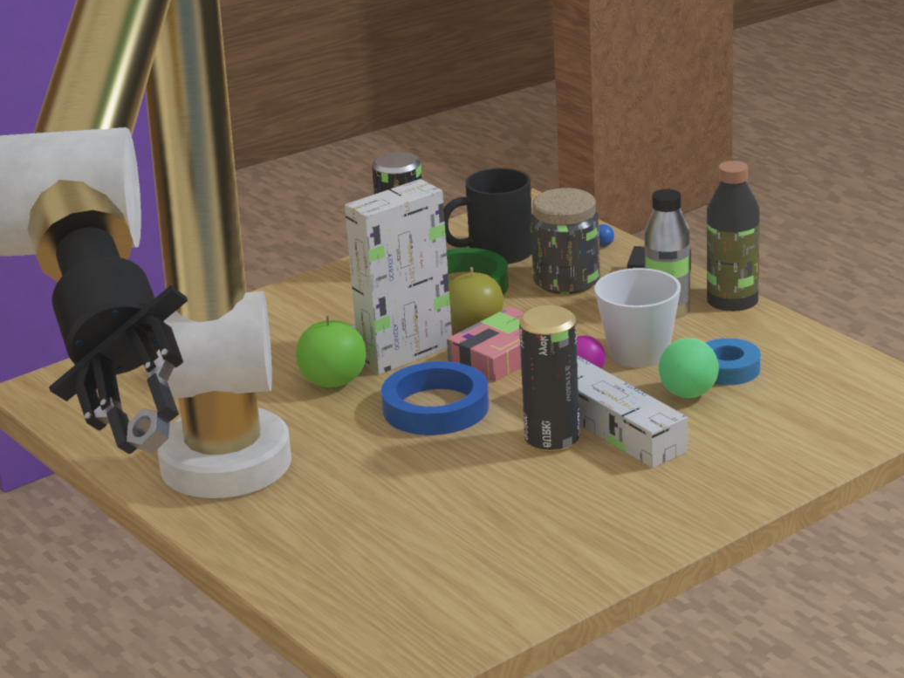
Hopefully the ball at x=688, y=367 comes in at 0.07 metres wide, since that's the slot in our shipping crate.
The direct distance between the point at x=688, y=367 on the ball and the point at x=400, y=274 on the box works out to 0.31 metres.
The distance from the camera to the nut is 1.46 metres.
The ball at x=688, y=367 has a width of 0.06 metres.
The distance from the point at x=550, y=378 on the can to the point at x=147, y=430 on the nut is 0.58 metres.
